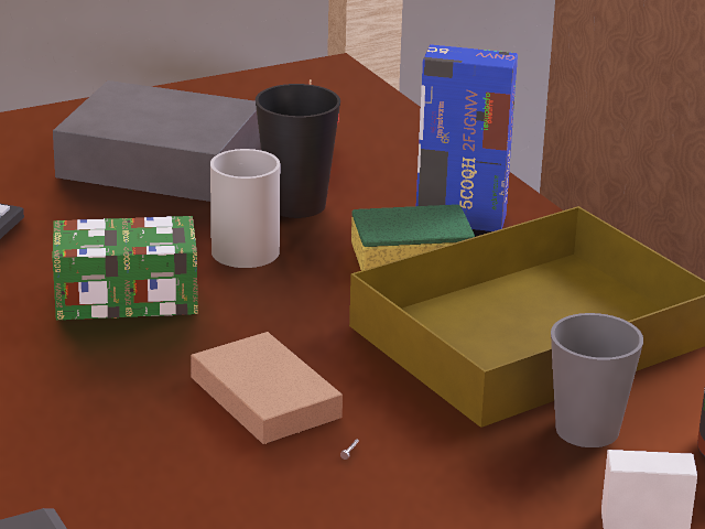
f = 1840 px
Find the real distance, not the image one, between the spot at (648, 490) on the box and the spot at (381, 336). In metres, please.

0.32

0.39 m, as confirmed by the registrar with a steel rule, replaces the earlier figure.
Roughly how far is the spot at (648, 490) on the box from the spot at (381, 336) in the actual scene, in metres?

0.39

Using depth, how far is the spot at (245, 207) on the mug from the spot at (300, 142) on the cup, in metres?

0.13

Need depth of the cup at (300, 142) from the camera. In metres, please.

2.13

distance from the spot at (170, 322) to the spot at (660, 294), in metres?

0.53

